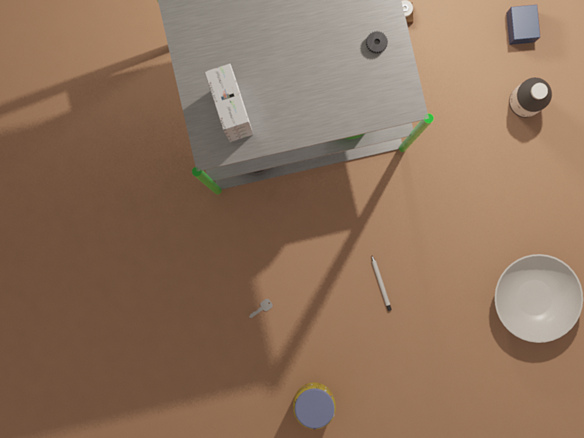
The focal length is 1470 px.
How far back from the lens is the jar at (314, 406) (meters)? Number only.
2.86

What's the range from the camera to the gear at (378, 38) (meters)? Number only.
2.38

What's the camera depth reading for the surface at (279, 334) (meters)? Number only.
2.99

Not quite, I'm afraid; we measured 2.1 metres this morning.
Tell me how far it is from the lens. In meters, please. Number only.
2.1

